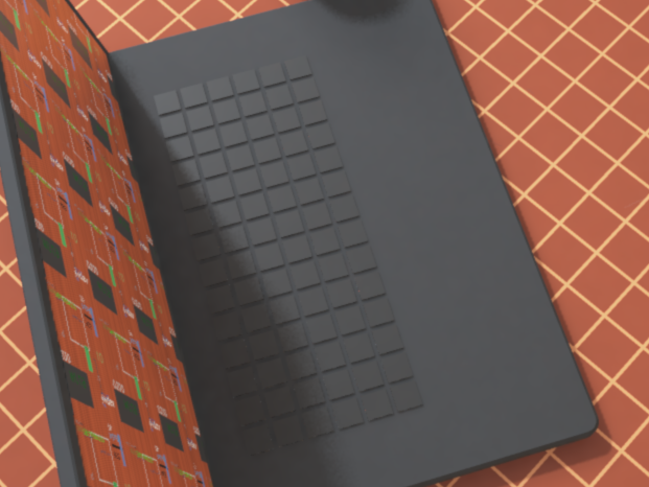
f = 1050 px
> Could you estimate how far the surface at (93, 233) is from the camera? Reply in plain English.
About 0.559 metres from the camera.
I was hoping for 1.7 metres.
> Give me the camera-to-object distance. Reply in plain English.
Roughly 0.559 metres.
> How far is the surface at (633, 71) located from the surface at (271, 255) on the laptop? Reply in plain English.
0.292 metres
